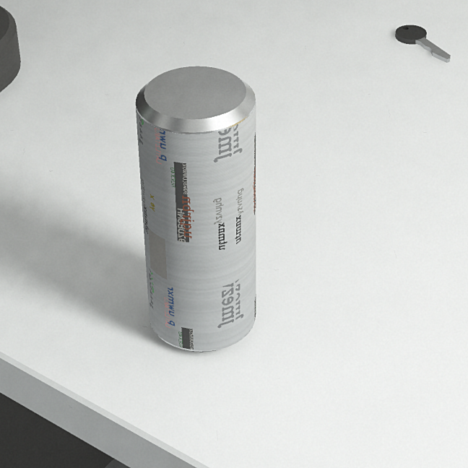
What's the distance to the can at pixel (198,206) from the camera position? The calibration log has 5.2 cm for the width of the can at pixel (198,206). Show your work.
Actual size = 5.2 cm (from the question)
Opposite edges: (142, 209), (255, 209)
Size in pixels = 255 - 142 = 113 px
Focal length ≈ 1260 px
Distance from the camera = focal length · actual size / size in pixels = 1260 · 5.2 / 113 = 58.0 cm
